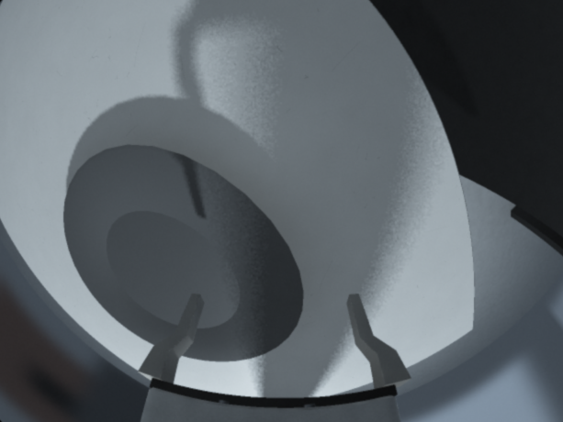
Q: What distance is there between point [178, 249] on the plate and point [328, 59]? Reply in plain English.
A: ~16 cm
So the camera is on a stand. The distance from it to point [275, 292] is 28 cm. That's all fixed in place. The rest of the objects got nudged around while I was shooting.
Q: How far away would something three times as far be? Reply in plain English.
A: That would be 84 cm.
